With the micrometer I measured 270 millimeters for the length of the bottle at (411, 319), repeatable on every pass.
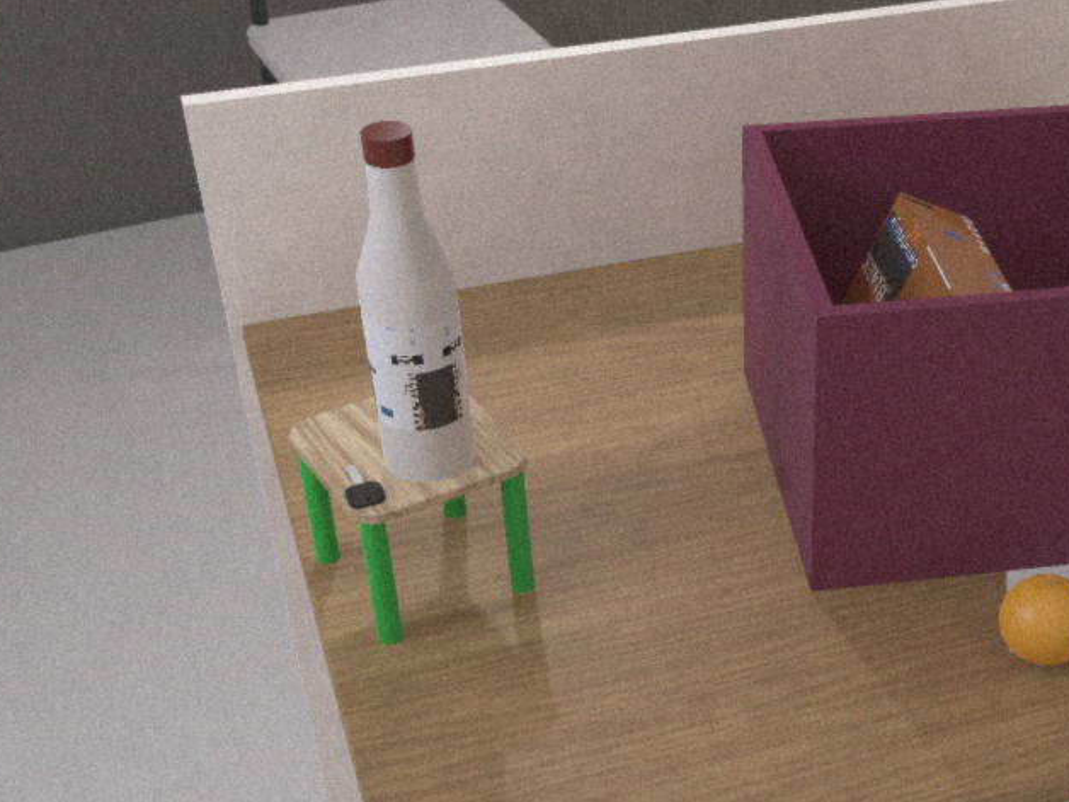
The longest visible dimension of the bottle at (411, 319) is 270 millimeters.
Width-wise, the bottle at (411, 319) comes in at 68 millimeters.
